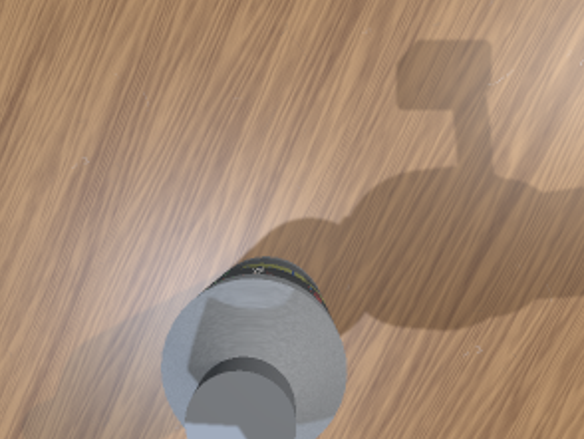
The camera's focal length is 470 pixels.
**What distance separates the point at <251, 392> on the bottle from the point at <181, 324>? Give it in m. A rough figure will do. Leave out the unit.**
0.05

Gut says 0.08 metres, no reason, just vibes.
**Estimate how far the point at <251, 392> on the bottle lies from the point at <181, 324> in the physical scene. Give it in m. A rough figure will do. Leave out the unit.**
0.05

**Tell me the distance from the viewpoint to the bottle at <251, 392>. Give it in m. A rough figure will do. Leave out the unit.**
0.12

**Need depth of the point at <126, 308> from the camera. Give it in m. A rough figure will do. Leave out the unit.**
0.27

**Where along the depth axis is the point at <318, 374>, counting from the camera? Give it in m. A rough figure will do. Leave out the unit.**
0.15

